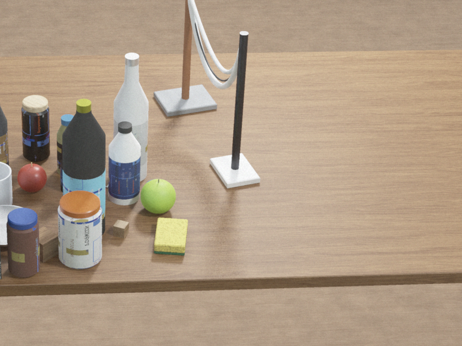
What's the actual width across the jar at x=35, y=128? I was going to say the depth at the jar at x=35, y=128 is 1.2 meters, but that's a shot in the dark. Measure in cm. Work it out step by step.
Depth ≈ 307.5 cm
Edges: (22, 128), (49, 128)
Apparent size = 49 − 22 = 27 px
Focal length ≈ 1370 px
Physical size = depth × apparent size / focal length = 307.5 × 27 / 1370 = 6.1 cm
